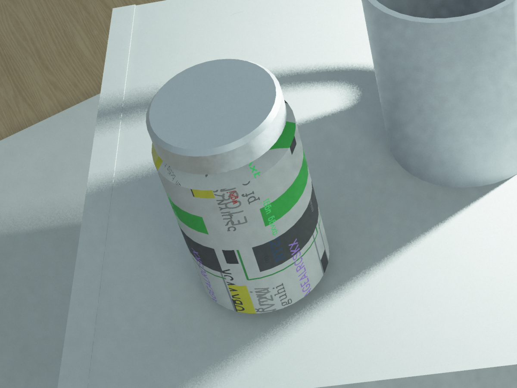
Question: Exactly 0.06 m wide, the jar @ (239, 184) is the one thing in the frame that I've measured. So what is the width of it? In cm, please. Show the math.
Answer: Actual size ≈ 6.0 cm, as given
There's nothing to calculate: the width is 6.0 cm.
